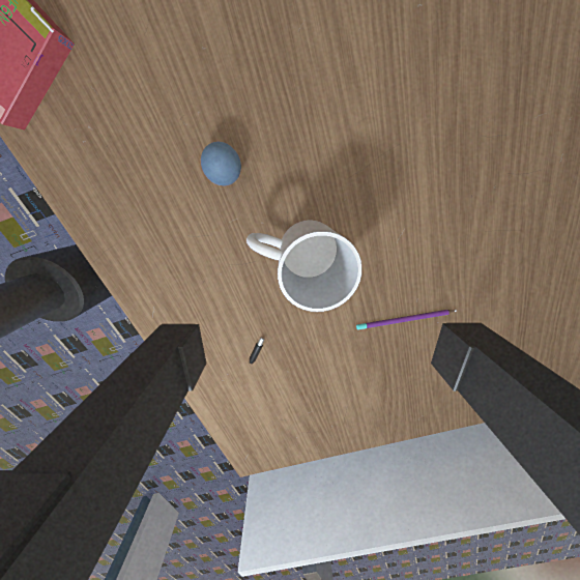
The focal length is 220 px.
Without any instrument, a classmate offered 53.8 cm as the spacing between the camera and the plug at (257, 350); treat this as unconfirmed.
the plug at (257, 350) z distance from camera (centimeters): 33.5
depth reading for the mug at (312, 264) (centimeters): 29.1
